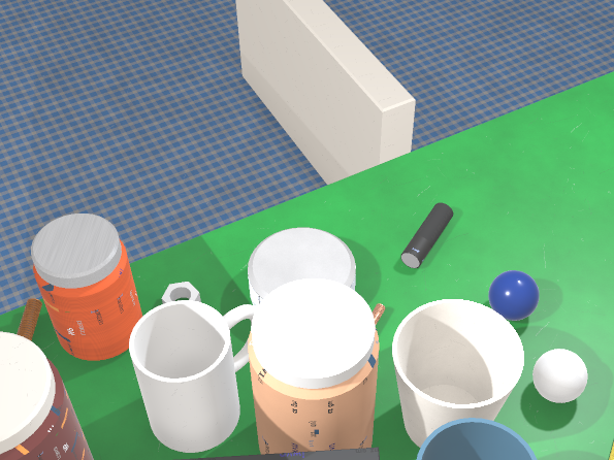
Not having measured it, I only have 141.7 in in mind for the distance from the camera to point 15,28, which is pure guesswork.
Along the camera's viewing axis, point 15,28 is 101.3 in out.
